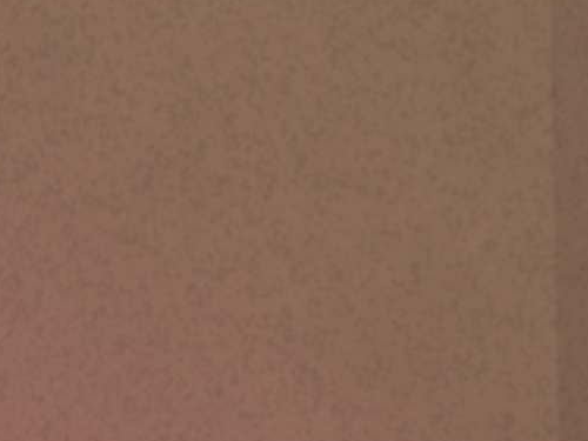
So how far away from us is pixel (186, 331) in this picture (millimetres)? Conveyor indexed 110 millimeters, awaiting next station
1020 mm
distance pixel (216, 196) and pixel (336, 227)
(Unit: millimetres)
27 mm
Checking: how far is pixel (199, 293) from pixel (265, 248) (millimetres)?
17 mm
